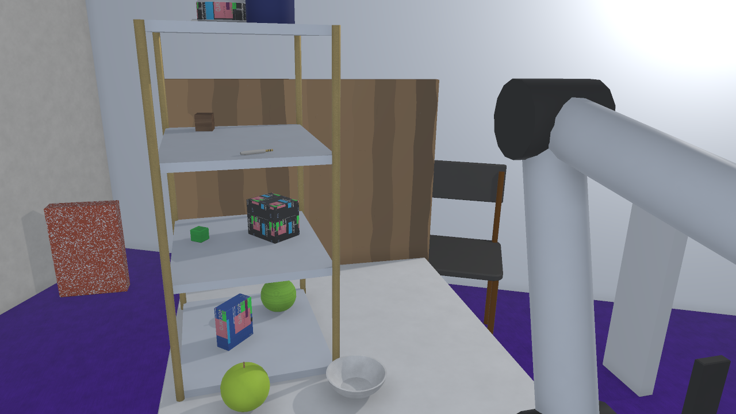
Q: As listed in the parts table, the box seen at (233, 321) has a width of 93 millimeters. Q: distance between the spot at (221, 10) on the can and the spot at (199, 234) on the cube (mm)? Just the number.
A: 516
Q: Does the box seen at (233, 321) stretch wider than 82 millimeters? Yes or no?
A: Yes.
